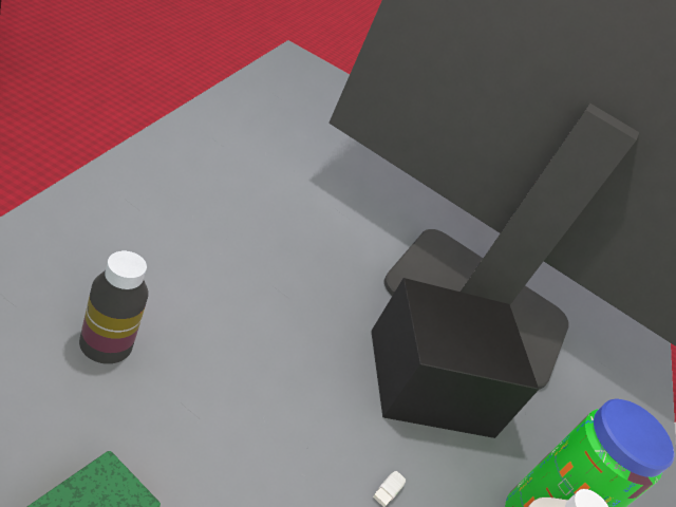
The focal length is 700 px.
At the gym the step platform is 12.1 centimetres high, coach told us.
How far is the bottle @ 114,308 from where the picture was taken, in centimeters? around 55.8 centimetres
